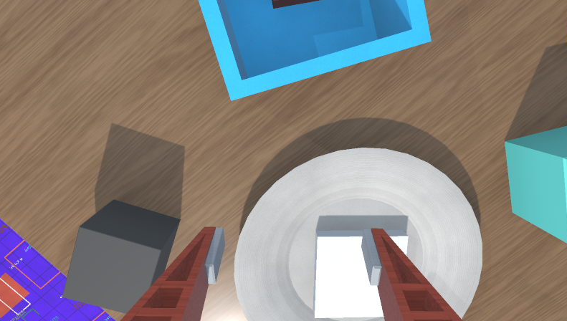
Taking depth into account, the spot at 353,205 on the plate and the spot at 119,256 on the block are 14.3 cm apart.
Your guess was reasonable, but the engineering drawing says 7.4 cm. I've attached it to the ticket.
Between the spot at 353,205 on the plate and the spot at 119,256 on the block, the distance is 7.4 cm.
